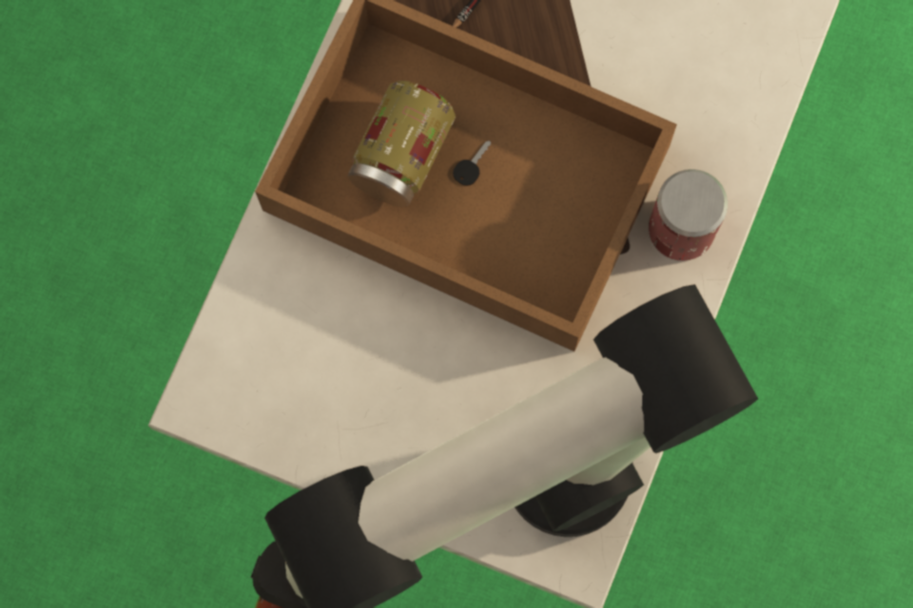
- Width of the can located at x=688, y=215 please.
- around 0.07 m
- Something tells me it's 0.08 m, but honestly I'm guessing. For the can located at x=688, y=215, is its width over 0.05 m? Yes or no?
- yes
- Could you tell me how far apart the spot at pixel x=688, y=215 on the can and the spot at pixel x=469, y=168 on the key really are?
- around 0.27 m
